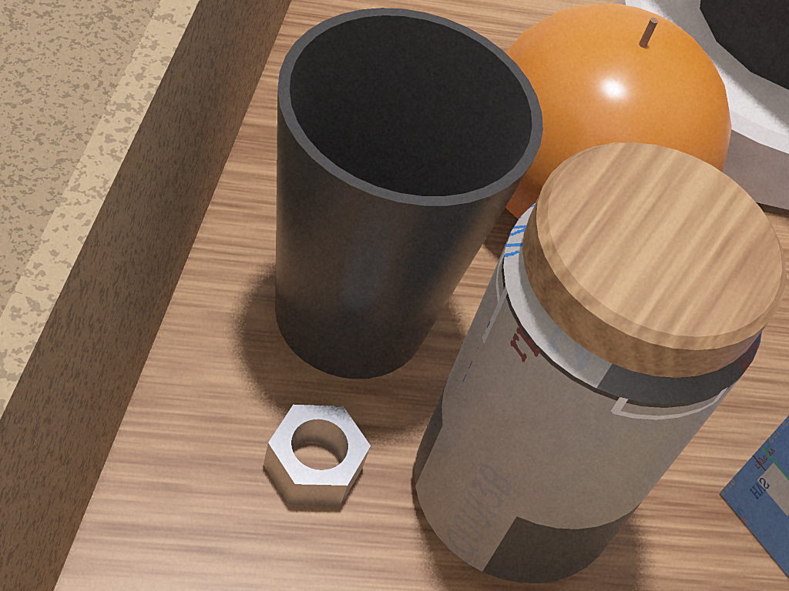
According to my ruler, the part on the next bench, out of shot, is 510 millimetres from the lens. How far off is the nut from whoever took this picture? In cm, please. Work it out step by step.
Actual size ≈ 2.6 cm
Edges: (275, 431), (355, 478)
Apparent size = √((355 - 275)² + (478 - 431)²) = 93 px
Focal length ≈ 1240 px
Distance from the camera = focal length × actual size / apparent size = 1240 × 2.6 / 93 = 34.7 cm
